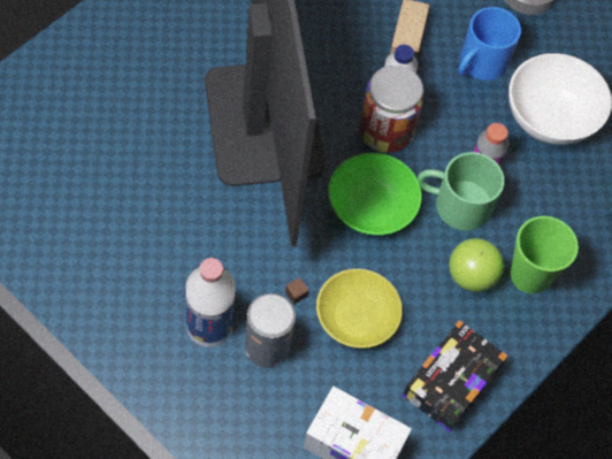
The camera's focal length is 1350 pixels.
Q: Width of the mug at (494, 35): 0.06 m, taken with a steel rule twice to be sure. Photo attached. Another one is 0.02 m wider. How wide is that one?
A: 0.08 m
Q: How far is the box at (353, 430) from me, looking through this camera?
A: 1.42 m
